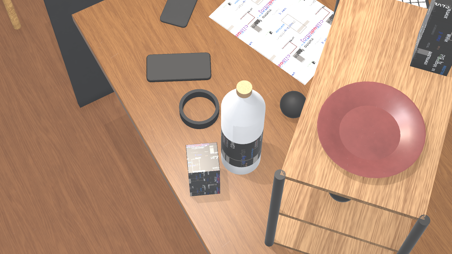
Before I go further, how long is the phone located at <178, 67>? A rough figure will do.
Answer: 15 cm
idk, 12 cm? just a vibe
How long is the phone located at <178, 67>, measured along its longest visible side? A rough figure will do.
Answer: 15 cm
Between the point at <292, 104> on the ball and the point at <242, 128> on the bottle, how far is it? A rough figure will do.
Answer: 25 cm
